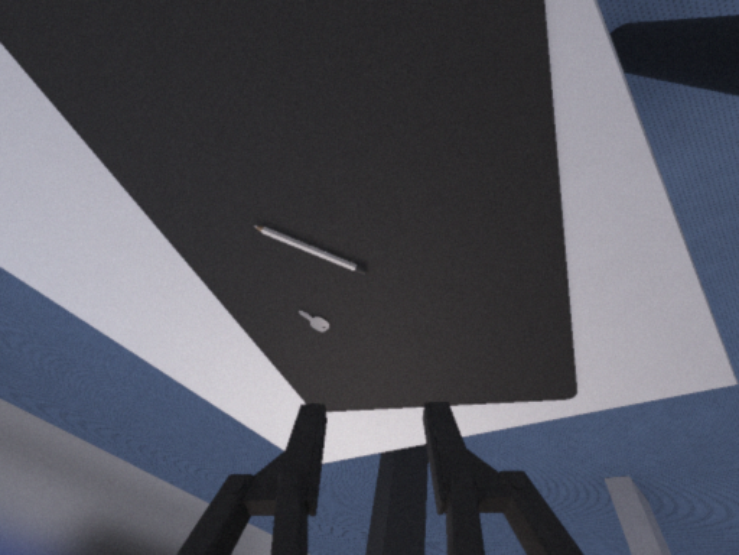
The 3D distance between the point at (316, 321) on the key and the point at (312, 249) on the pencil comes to 11.7 centimetres.
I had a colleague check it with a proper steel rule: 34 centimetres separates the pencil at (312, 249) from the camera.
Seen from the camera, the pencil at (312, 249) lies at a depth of 34 centimetres.
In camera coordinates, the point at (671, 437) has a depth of 151 centimetres.
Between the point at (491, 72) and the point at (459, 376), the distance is 35.1 centimetres.
